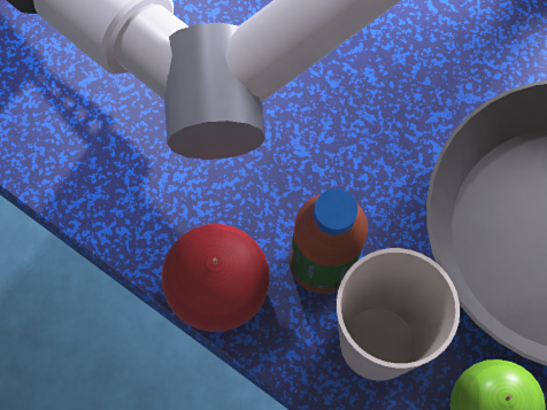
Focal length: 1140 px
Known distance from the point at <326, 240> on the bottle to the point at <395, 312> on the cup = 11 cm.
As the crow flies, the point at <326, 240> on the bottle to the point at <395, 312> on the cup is 11 cm.
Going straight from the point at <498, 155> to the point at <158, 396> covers 65.1 cm.
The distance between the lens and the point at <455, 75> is 88.3 cm.
